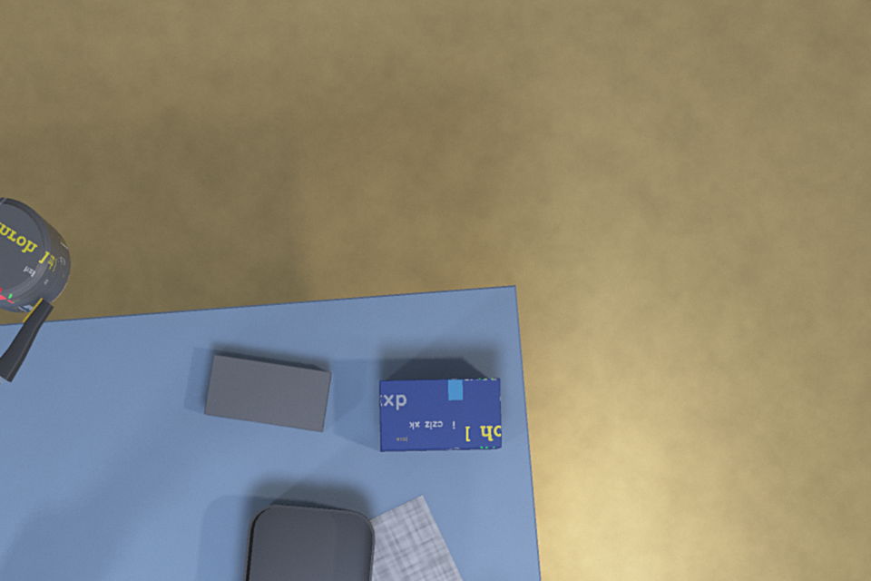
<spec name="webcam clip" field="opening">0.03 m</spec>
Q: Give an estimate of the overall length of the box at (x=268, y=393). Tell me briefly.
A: Around 0.12 m long.
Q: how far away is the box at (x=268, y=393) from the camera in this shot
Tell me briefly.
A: That's 1.76 m.
